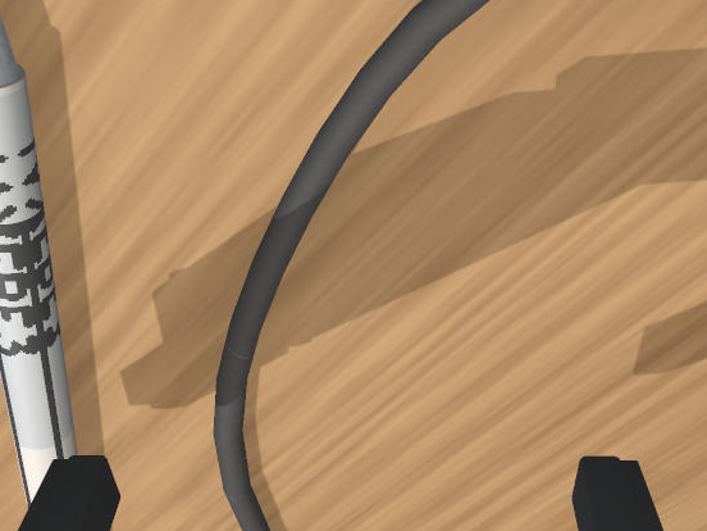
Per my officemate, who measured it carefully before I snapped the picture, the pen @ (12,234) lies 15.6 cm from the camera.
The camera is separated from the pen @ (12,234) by 15.6 cm.
